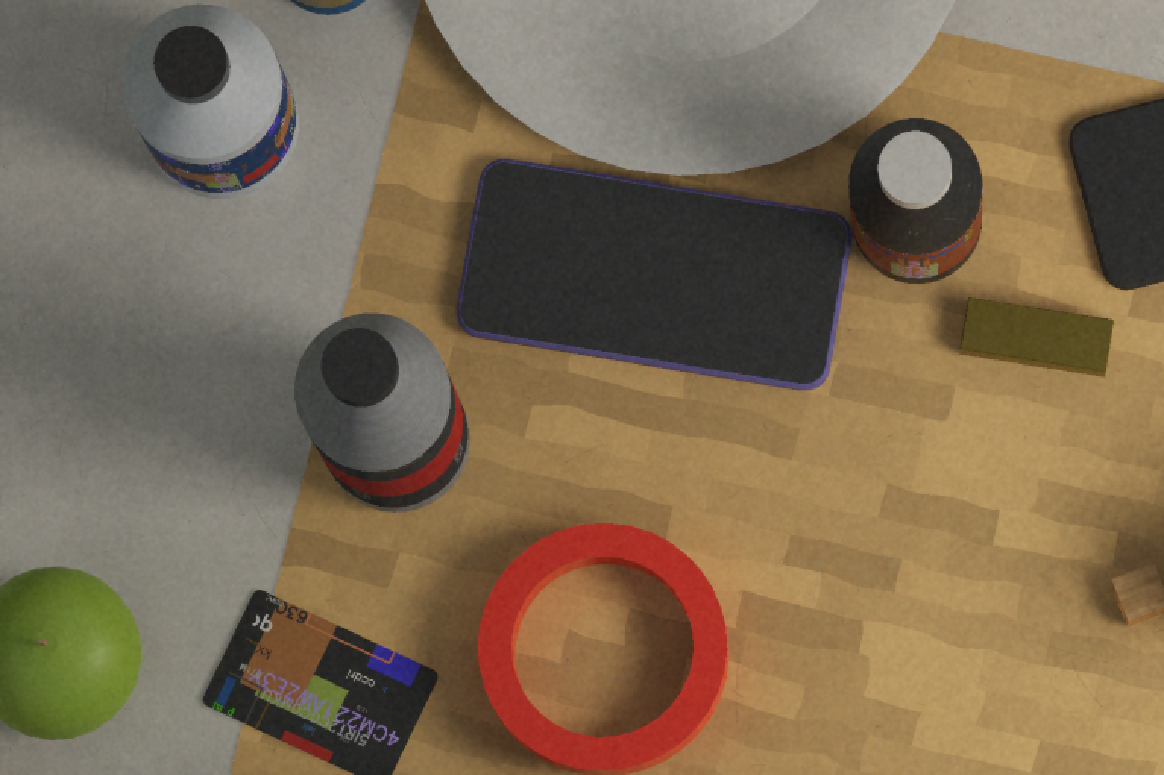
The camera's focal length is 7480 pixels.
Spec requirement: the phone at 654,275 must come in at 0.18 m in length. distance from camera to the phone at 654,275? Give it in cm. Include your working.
Physical size: about 15.9 cm
Endpoints: (468, 244), (839, 304)
Apparent size = sqrt((839 - 468)^2 + (304 - 244)^2) = 376 px
Depth = focal length * physical size / apparent size = 7480 * 15.9 / 376 = 316.3 cm
